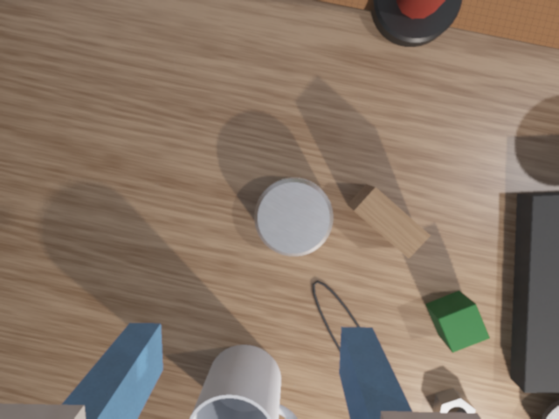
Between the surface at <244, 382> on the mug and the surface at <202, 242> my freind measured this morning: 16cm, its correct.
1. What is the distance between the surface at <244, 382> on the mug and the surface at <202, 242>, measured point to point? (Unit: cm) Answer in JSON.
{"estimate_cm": 16}
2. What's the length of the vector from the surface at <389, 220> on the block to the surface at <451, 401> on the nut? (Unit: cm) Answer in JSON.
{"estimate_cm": 23.4}
